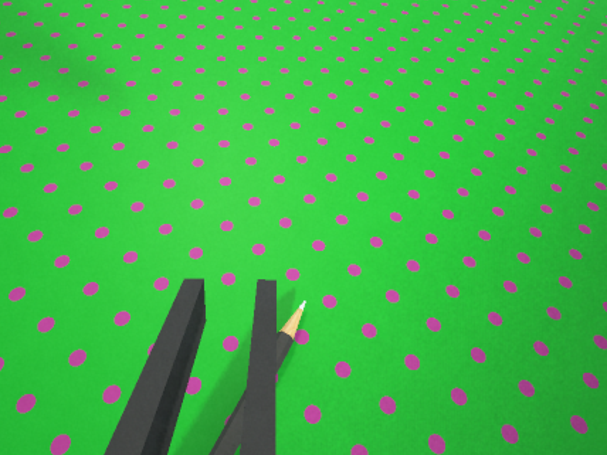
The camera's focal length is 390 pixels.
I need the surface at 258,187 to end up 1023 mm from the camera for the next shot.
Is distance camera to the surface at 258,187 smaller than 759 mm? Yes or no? Yes.
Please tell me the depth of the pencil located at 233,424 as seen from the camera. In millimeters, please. 151 mm from the camera.
